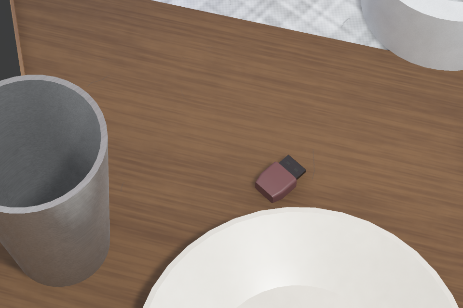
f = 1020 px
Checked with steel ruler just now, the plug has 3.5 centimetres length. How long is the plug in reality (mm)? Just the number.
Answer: 35
